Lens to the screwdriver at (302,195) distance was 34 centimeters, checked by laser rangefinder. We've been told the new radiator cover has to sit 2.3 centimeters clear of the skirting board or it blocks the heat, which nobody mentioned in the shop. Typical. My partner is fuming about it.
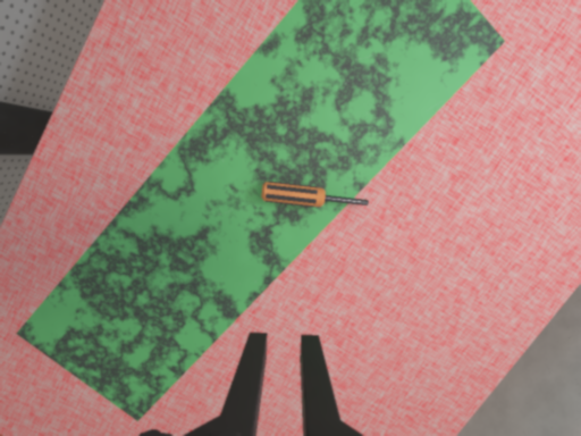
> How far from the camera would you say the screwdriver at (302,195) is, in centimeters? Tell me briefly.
34 centimeters.
